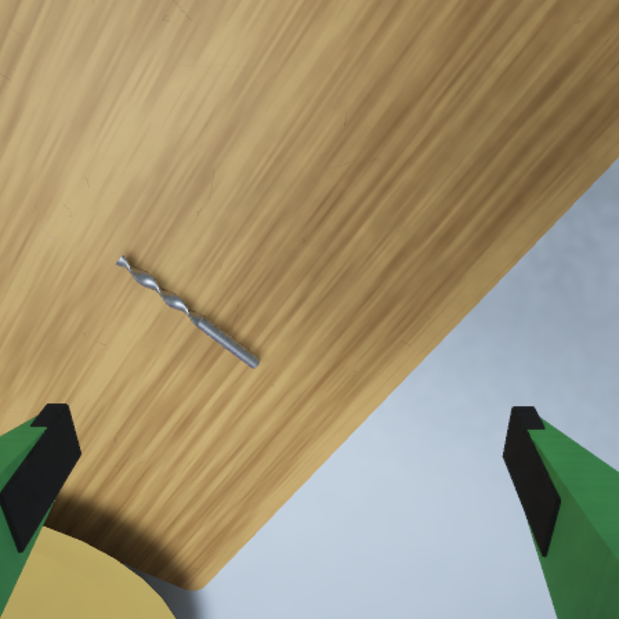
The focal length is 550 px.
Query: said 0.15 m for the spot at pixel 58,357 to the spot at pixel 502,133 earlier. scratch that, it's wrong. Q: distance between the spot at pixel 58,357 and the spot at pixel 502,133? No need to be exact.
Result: 0.2 m.
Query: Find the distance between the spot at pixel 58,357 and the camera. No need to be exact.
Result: 0.23 m.
